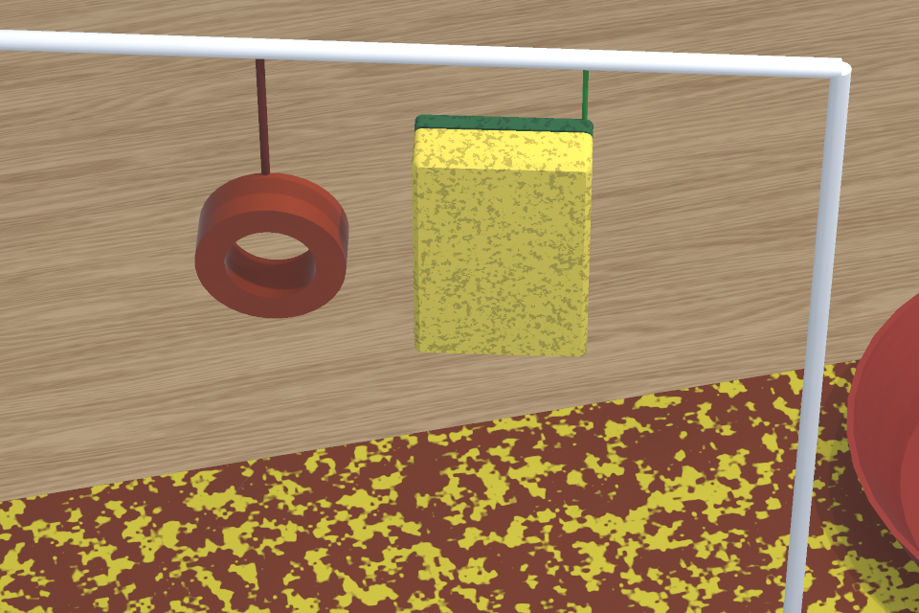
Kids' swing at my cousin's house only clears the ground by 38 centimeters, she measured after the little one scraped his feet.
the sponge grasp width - 6 centimeters
